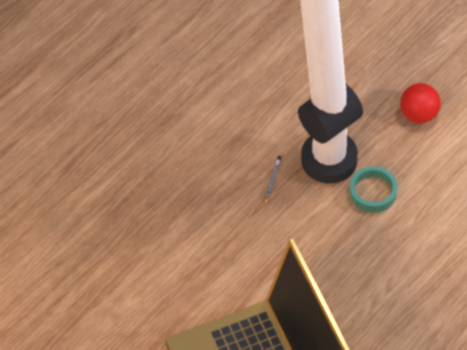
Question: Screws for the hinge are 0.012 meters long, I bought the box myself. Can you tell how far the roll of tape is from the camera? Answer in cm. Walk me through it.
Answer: Actual size ≈ 9.2 cm
Edges: (350, 189), (396, 189)
Apparent size = 396 - 350 = 46 px
Focal length ≈ 1610 px
Distance = focal length * actual size / apparent size = 1610 * 9.2 / 46 = 322.0 cm
